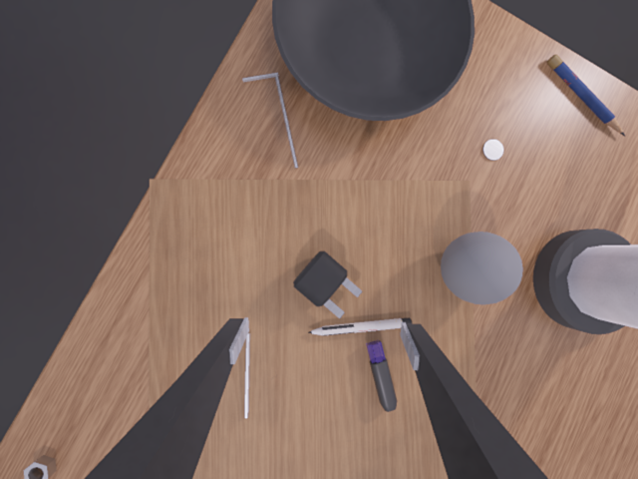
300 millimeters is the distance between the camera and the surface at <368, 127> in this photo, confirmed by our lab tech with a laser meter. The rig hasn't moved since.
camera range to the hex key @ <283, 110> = 290 millimeters
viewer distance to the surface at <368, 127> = 300 millimeters
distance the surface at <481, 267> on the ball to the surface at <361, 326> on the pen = 115 millimeters
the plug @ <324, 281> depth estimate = 262 millimeters
